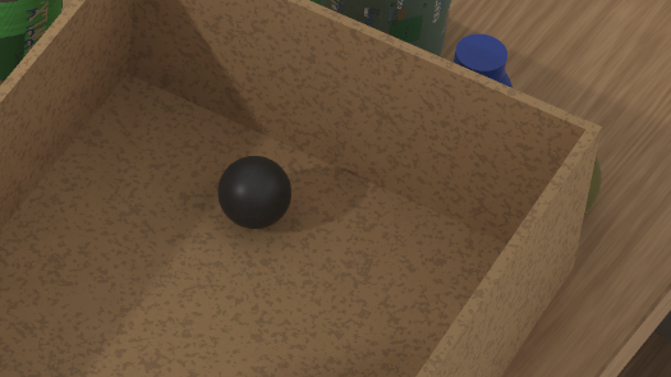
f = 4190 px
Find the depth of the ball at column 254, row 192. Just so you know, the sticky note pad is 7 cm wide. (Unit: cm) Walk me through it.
True size ~ 4.2 cm
Endpoints: (217, 192), (290, 192)
Size in pixels = 290 - 217 = 73 px
Distance = focal length * true size / size in pixels = 4190 * 4.2 / 73 = 241.1 cm
